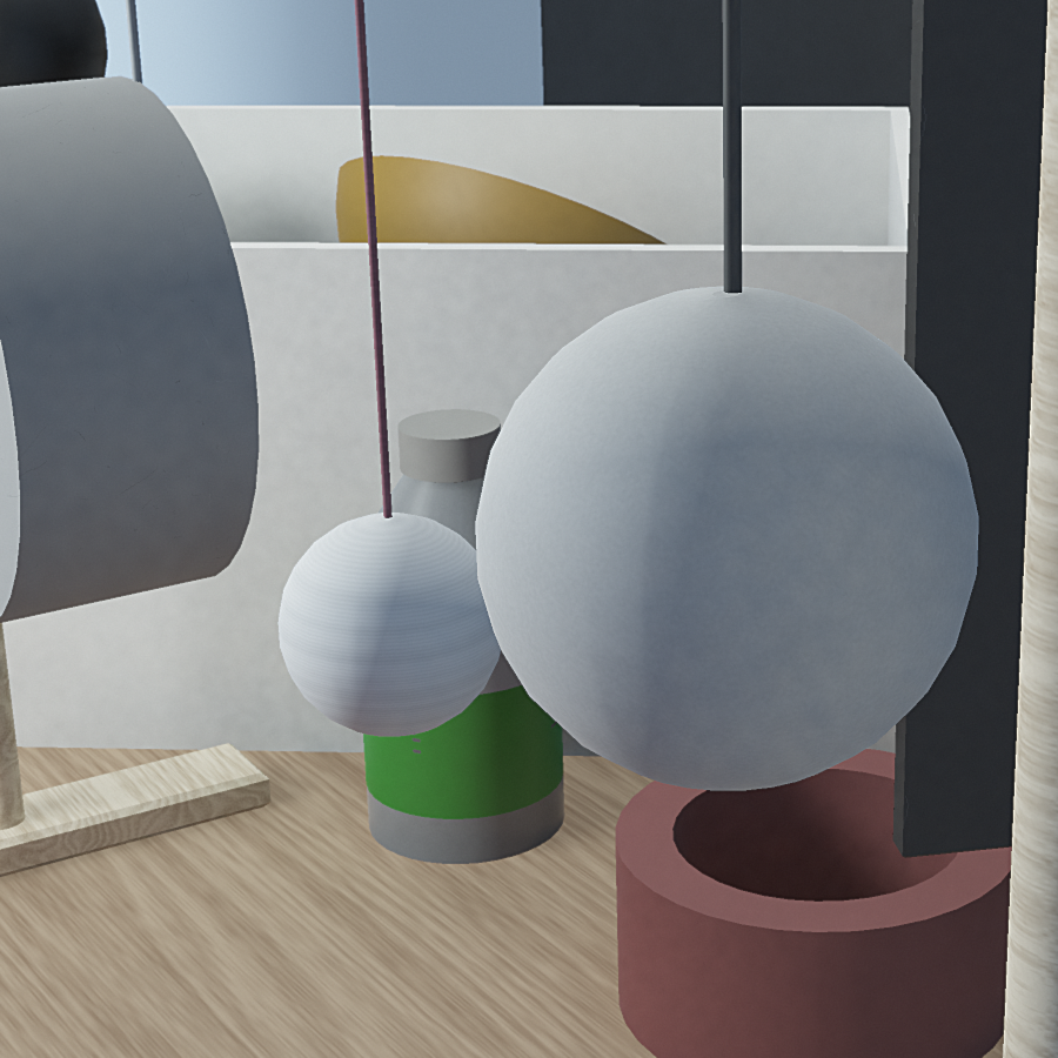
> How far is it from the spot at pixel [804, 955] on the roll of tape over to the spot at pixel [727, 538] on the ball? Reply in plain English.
It's about 31 cm.
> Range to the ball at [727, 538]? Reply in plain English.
Somewhere near 28 cm.
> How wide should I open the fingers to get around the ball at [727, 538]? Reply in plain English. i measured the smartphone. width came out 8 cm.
About 6 cm.
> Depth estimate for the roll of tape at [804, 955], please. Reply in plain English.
I'd say 56 cm.
